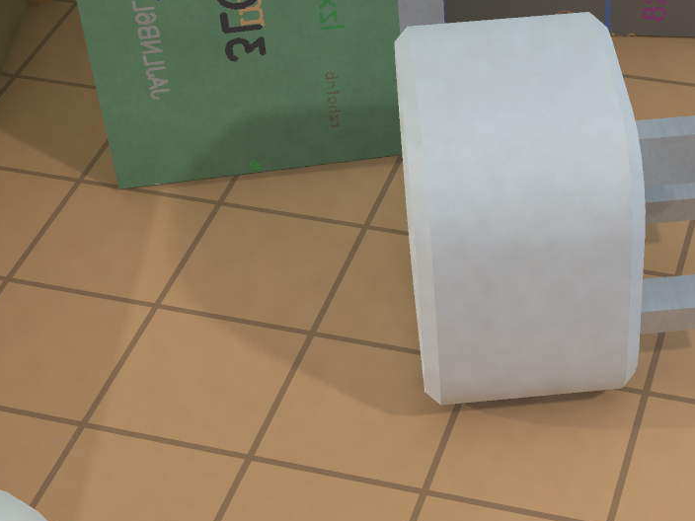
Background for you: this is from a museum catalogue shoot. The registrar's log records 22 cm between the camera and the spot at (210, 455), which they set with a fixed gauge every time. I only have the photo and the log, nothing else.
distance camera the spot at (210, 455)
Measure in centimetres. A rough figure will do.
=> The answer is 22 cm.
